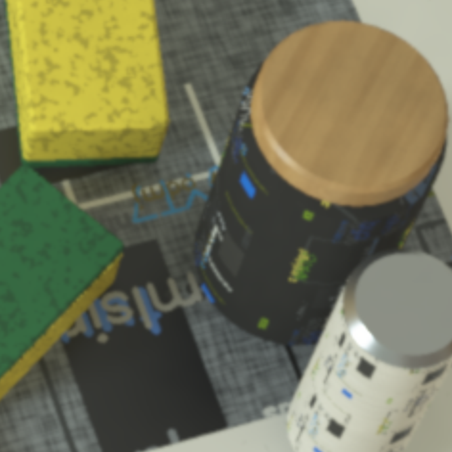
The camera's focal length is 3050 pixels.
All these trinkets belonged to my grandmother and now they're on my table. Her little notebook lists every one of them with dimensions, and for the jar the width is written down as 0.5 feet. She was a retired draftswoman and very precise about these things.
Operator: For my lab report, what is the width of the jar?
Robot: 0.5 feet.
